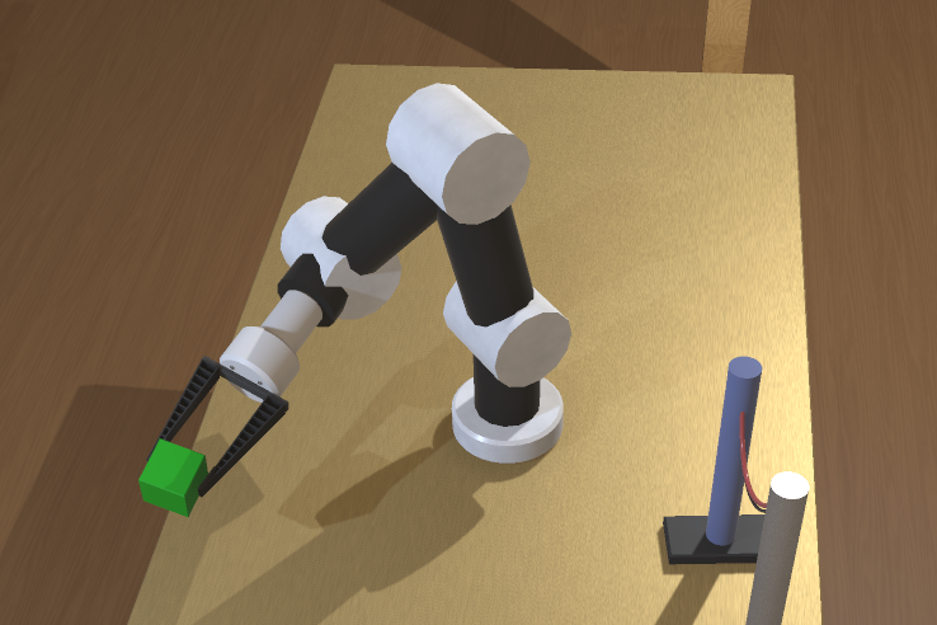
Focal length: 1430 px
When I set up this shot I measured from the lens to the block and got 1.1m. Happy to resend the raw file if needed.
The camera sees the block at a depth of 1.1m.
